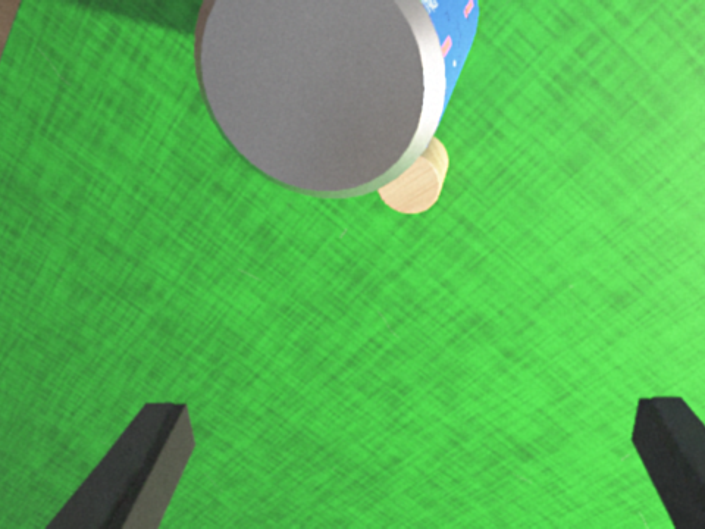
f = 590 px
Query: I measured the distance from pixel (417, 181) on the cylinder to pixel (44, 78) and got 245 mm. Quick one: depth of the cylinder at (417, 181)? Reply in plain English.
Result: Relative to the camera, the cylinder at (417, 181) sits at a depth of 313 mm.
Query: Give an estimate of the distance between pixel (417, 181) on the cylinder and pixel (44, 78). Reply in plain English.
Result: The straight-line distance between pixel (417, 181) on the cylinder and pixel (44, 78) is 245 mm.
